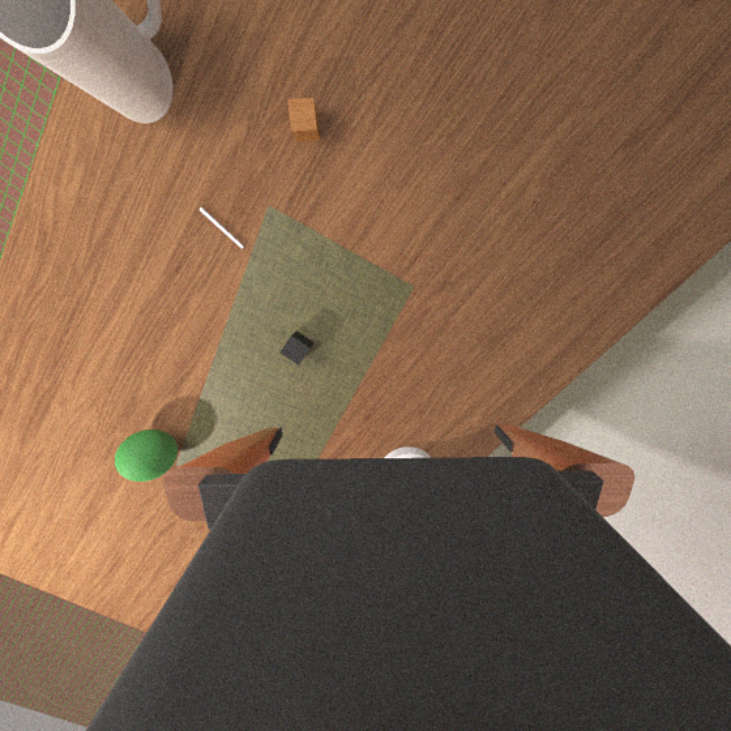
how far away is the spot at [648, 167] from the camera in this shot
32.4 cm.

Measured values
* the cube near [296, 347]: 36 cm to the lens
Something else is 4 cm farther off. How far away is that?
40 cm.

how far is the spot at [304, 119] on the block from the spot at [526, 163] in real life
24.9 cm.

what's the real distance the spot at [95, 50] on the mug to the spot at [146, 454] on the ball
41.1 cm.

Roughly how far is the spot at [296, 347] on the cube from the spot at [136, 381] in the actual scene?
25.6 cm.

